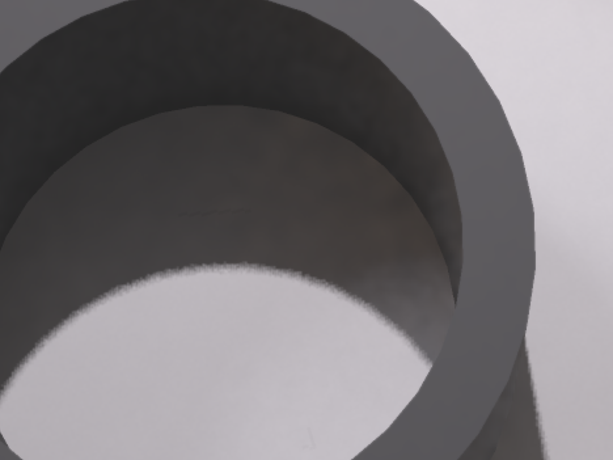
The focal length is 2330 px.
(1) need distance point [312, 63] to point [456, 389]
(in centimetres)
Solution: 6.3 centimetres.
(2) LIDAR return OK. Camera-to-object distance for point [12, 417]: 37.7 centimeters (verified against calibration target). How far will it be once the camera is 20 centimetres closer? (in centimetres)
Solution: 17.7 centimetres.
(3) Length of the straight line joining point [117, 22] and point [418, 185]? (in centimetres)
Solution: 5.7 centimetres.
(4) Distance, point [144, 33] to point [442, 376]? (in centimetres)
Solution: 7.4 centimetres.
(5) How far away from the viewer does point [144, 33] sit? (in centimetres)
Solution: 35.7 centimetres.
